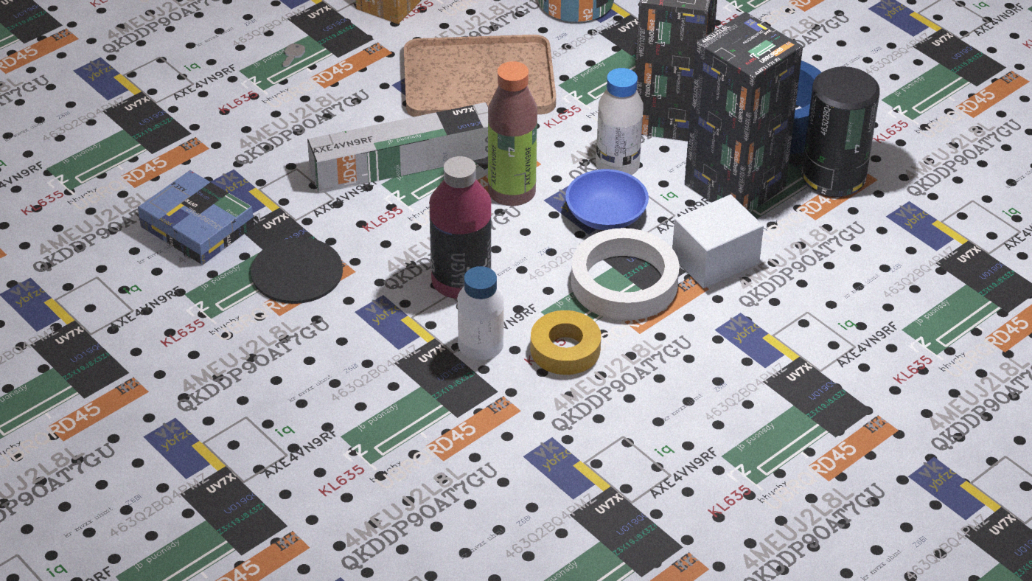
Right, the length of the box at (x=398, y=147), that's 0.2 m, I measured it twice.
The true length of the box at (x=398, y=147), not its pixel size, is 0.2 m.
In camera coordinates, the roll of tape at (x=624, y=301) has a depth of 2.2 m.
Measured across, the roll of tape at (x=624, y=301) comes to 0.1 m.
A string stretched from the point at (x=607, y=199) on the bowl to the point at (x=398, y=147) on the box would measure 0.2 m.
